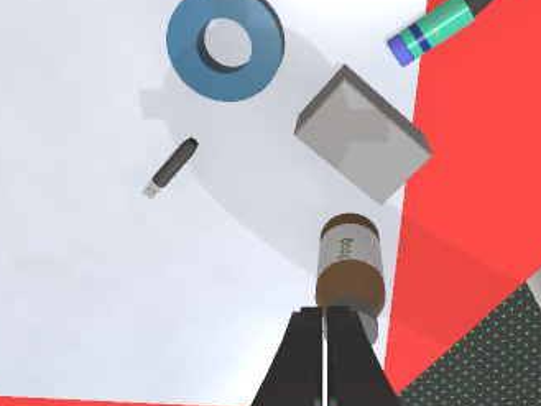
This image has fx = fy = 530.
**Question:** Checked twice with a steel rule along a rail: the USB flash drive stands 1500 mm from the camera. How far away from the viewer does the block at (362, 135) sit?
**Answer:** Around 297 mm.

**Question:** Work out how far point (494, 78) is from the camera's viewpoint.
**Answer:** Around 312 mm.

